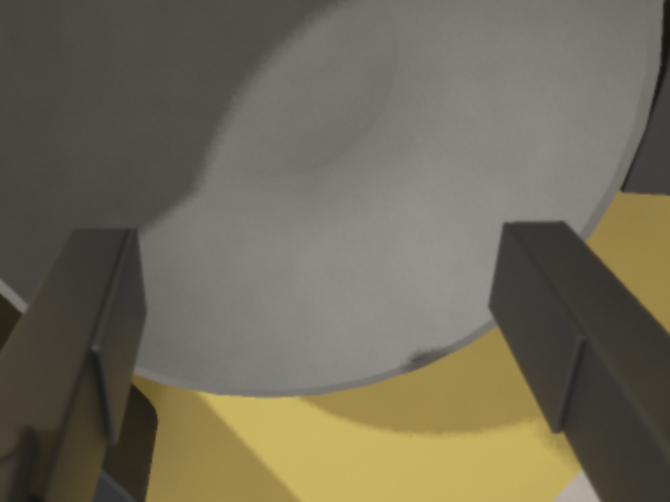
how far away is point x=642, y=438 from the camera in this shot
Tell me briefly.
In camera coordinates, point x=642, y=438 has a depth of 0.078 m.
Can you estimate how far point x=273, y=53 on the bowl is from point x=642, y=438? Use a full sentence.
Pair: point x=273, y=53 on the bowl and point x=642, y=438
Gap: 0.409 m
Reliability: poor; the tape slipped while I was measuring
The distance from point x=273, y=53 on the bowl to point x=642, y=438 is 0.135 m.
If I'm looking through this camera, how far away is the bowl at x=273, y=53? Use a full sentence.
The camera sees the bowl at x=273, y=53 at a depth of 0.179 m.
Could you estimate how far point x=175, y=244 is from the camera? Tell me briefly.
The camera is separated from point x=175, y=244 by 0.197 m.
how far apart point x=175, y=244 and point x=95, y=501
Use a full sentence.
The segment joining point x=175, y=244 and point x=95, y=501 has a length of 0.114 m.
